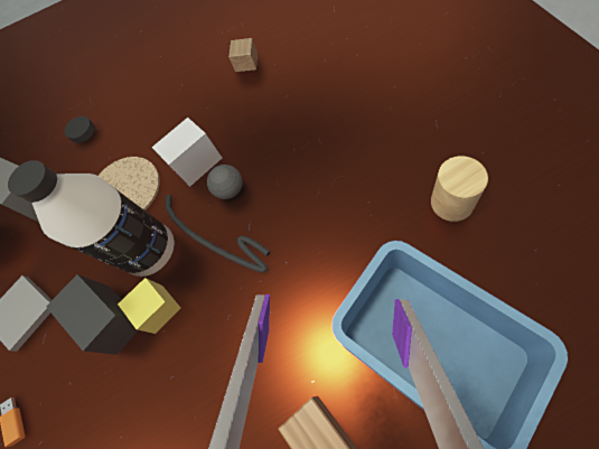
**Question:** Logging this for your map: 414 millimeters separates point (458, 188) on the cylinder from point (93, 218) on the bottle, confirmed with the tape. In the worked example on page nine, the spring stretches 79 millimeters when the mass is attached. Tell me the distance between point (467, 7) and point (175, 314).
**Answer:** Around 696 millimeters.

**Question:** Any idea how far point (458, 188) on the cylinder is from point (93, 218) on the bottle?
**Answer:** 414 millimeters.

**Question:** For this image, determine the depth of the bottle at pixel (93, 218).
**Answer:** Around 427 millimeters.

